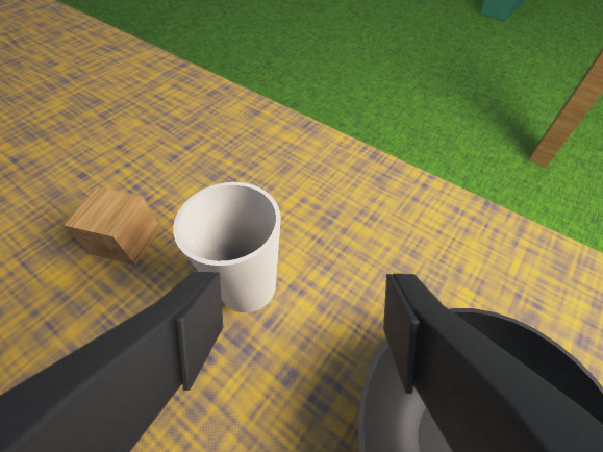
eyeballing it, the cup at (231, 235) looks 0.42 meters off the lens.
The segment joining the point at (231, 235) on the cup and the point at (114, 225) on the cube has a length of 0.097 meters.
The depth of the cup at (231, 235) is 0.278 meters.
